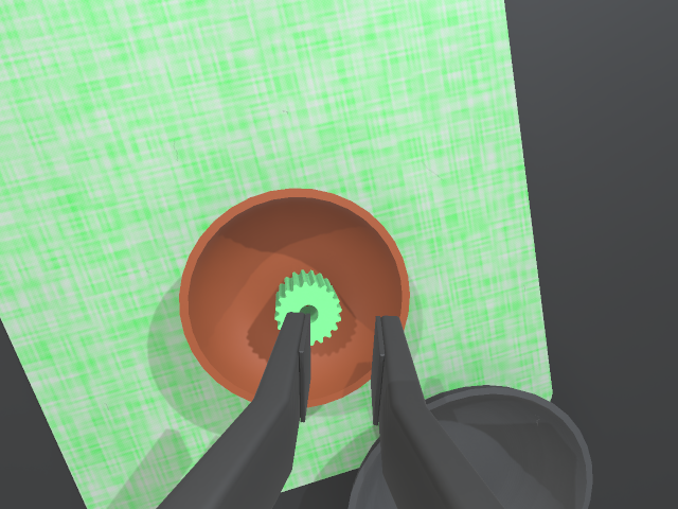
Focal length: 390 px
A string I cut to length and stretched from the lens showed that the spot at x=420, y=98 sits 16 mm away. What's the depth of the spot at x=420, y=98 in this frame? That 16 mm doesn't fit this picture. I'd estimate 15.7 centimetres.
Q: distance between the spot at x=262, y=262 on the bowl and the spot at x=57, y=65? 10 centimetres.
